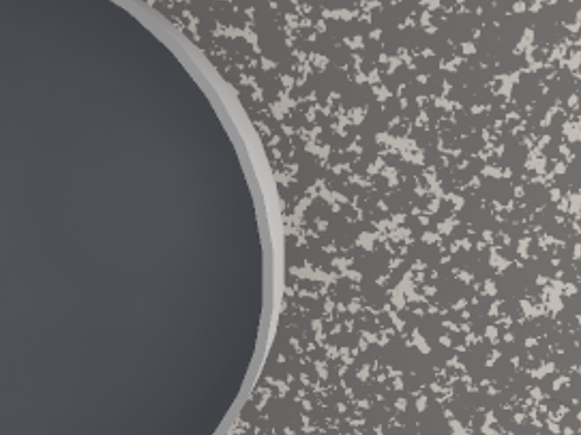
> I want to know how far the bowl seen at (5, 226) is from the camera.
30.1 centimetres.
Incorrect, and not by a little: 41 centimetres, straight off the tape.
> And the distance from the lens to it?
41 centimetres.
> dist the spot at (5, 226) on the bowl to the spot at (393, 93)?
21.1 centimetres.
